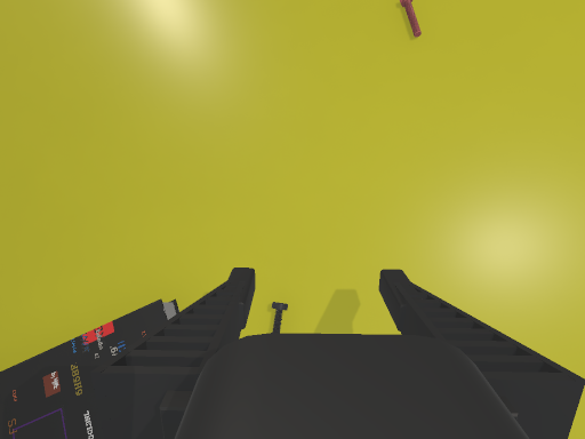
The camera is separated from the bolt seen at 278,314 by 19.3 cm.
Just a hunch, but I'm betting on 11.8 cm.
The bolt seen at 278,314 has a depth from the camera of 19.3 cm.
